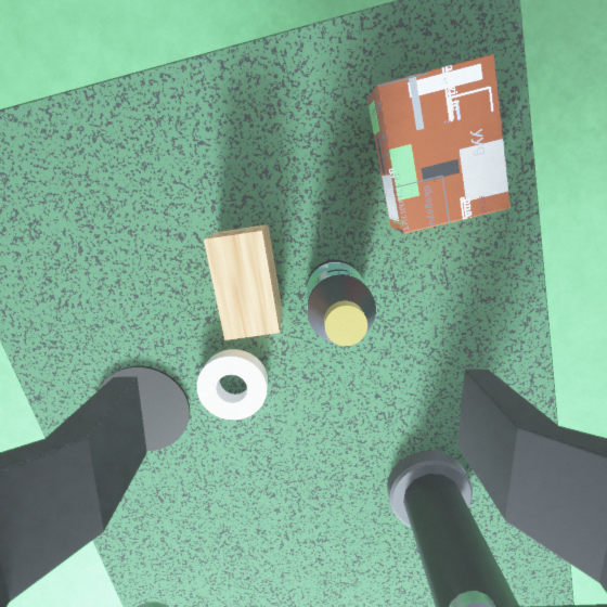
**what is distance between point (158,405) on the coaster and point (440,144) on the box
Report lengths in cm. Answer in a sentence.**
I'd say 36.5 centimeters.

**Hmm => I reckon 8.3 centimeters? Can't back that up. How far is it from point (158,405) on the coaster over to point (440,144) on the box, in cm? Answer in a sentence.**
I get 36.5 centimeters.

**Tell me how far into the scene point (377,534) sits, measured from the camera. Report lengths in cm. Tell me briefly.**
Close to 49.1 centimeters.

